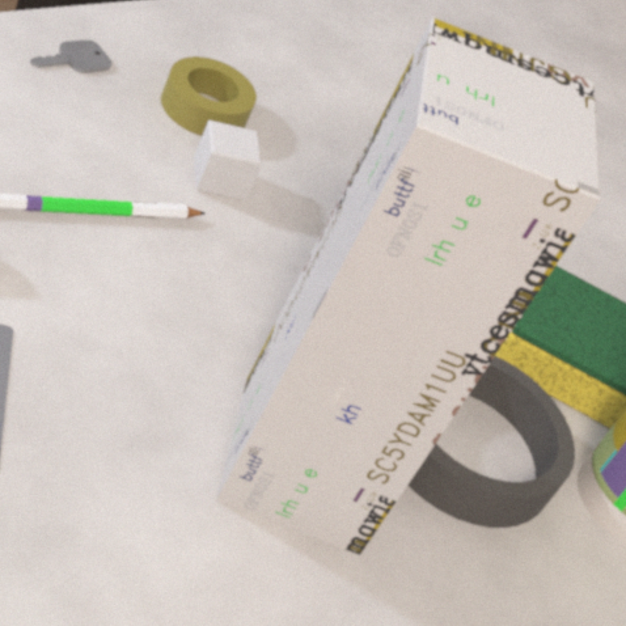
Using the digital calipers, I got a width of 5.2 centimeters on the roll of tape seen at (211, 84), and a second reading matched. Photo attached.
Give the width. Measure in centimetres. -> 5.2 centimetres, as you mentioned.
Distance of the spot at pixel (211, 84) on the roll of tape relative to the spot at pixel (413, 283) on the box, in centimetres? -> It comes to 34.5 centimetres.
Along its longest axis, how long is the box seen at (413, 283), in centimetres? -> 22.9 centimetres.
